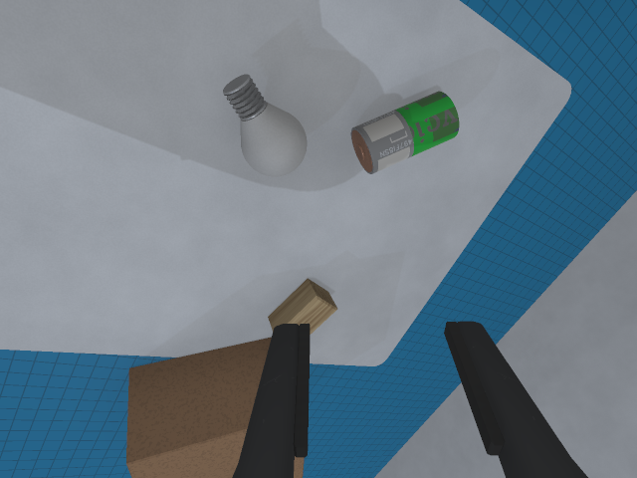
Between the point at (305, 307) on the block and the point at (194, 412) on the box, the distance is 8.8 cm.
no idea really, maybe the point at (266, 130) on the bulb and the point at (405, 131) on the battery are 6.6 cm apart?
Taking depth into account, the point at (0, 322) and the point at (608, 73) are 38.2 cm apart.
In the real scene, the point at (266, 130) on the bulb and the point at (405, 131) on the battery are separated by 7.1 cm, point to point.
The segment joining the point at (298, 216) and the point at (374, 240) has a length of 6 cm.
